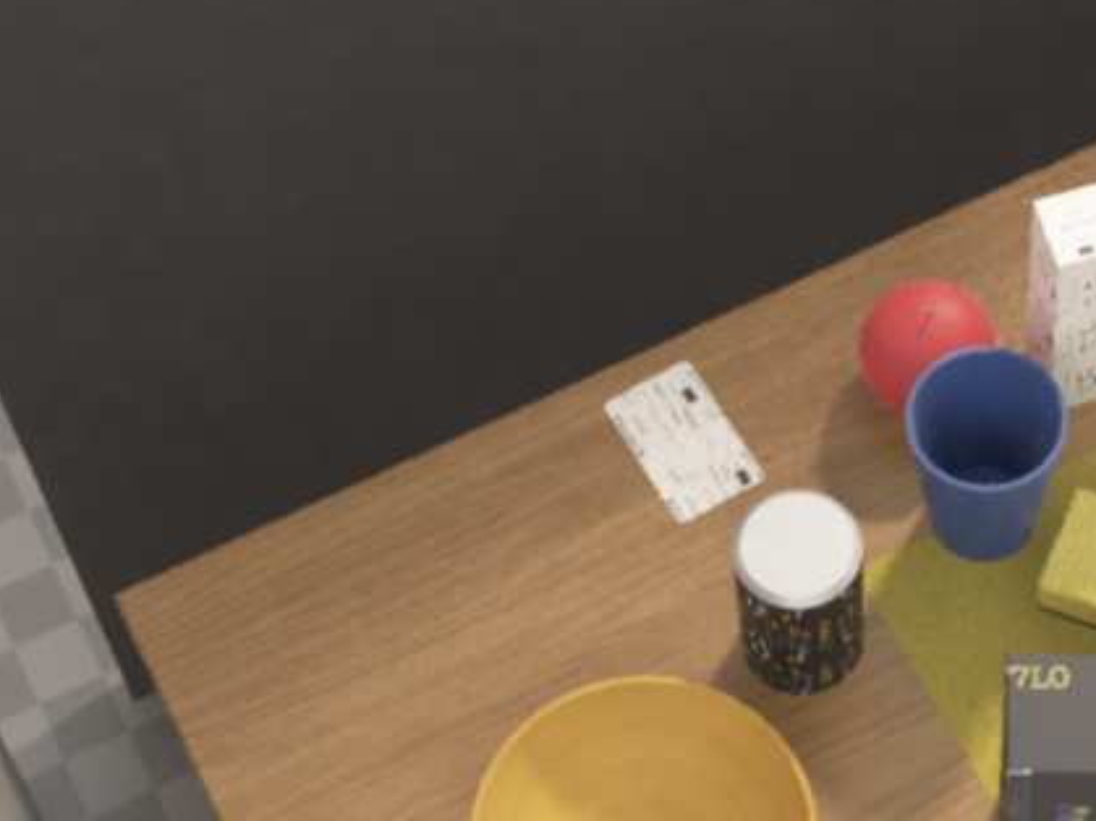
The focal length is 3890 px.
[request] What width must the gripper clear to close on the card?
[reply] Approx. 5 cm
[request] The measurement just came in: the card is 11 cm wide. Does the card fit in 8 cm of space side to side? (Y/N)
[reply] N
